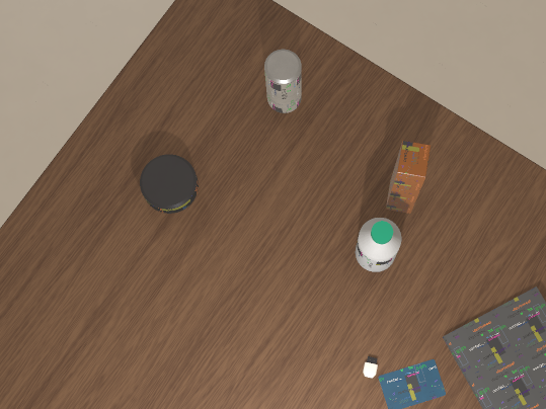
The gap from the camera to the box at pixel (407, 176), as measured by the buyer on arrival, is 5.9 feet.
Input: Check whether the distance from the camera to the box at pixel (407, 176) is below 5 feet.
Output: no
